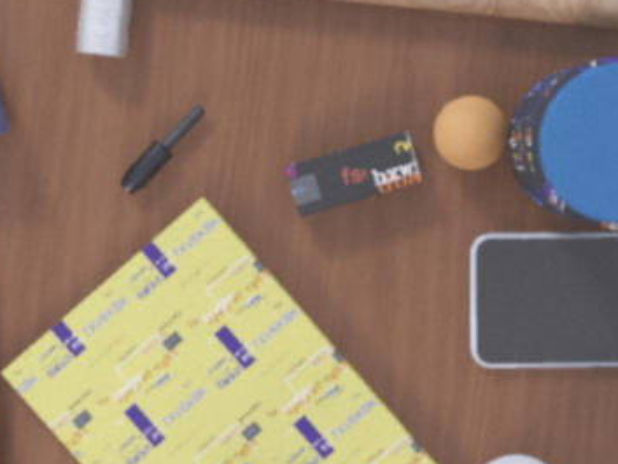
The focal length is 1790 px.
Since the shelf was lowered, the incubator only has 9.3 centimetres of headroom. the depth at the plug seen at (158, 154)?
Approx. 97.8 centimetres.

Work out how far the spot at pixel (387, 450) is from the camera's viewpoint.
Approx. 98.3 centimetres.

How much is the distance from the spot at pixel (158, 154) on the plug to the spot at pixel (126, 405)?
Approx. 13.8 centimetres.

